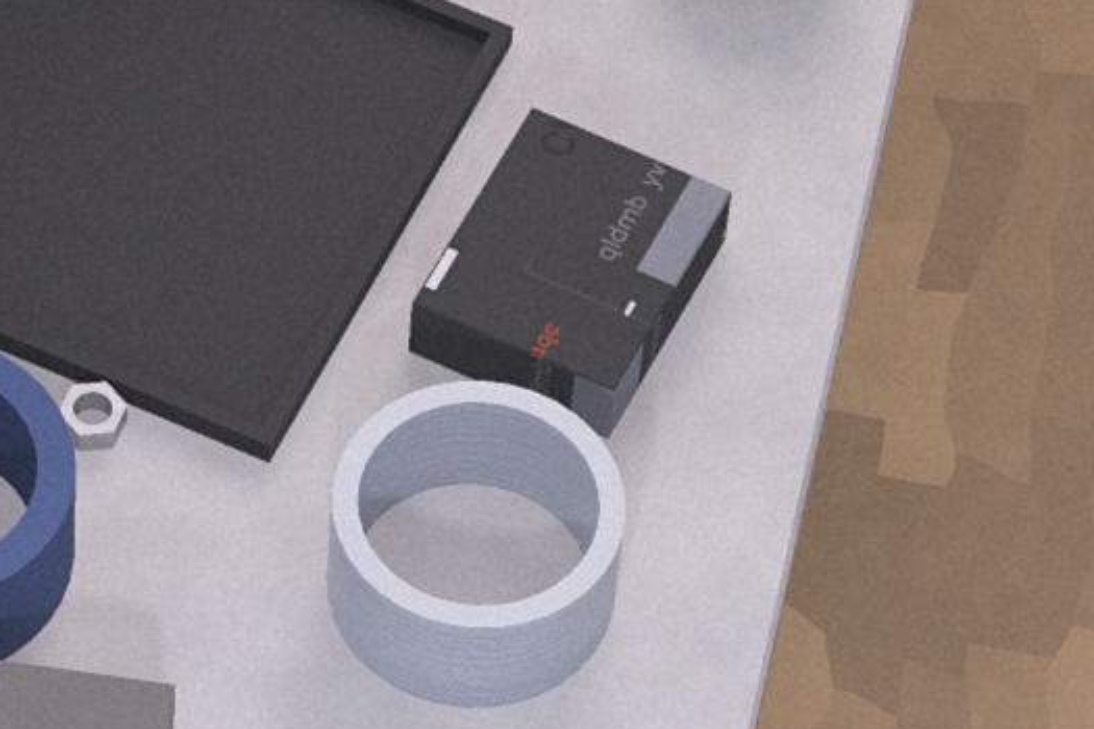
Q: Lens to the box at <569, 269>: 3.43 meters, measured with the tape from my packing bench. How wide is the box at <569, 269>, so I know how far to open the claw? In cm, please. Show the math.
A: Distance ≈ 343.0 cm, as given
Opposite edges: (470, 212), (671, 331)
Size in the image = √((671 - 470)² + (331 - 212)²) = 234 px
Focal length ≈ 7730 px
True size = distance · size in the image / focal length = 343.0 · 234 / 7730 = 10.4 cm
